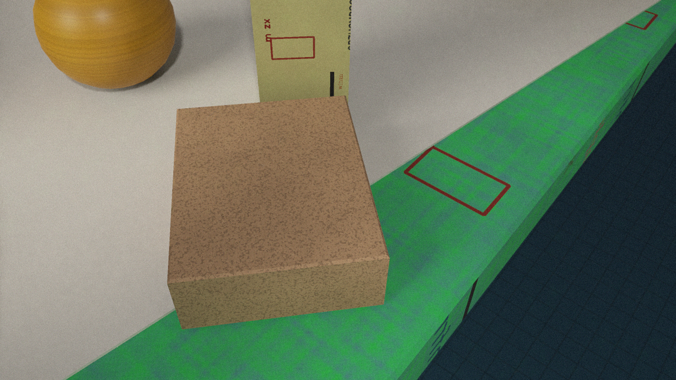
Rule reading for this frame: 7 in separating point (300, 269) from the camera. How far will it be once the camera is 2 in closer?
5 in

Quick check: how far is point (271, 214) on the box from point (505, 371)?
~42.9 in

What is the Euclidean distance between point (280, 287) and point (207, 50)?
~6.6 in

